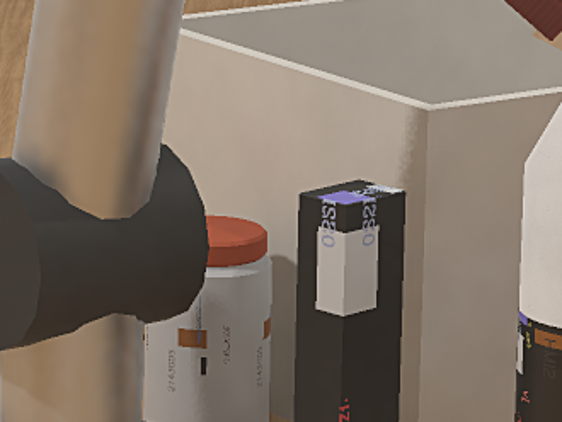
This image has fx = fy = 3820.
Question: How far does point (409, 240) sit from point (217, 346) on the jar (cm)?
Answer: 14

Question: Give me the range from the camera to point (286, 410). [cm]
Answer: 235

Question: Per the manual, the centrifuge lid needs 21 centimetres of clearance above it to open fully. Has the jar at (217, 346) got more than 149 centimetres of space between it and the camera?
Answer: yes

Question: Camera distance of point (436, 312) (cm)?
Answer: 223

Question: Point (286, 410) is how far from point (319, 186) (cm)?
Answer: 15

